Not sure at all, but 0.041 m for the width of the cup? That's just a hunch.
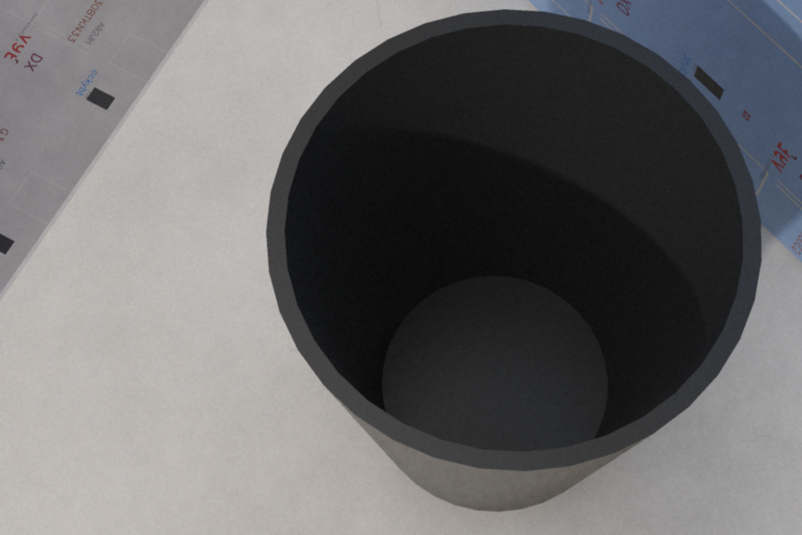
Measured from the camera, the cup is 0.318 m away.
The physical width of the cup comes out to 0.08 m.
